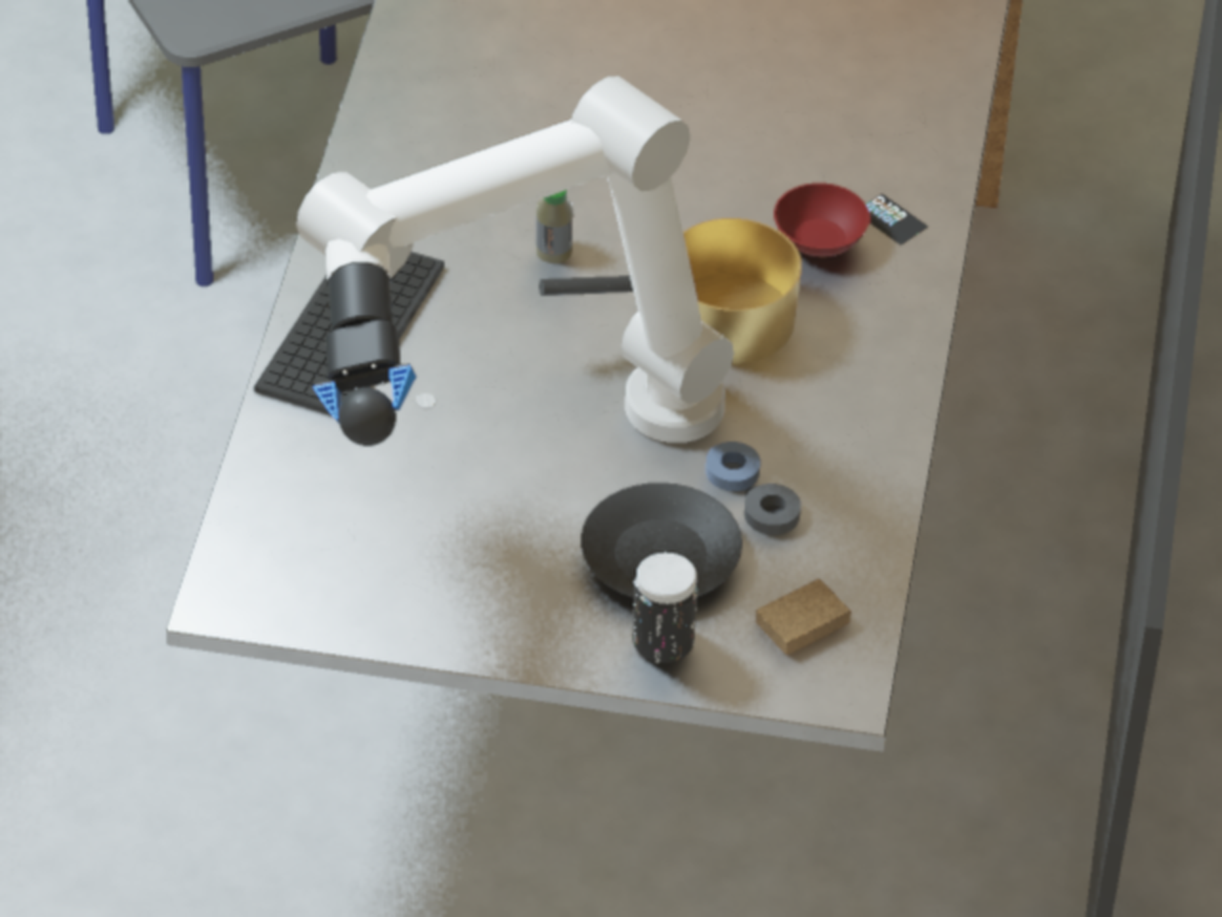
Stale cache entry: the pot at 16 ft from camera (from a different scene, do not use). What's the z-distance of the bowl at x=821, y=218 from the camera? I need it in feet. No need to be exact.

Roughly 18 ft

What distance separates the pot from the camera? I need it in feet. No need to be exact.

Roughly 18 ft

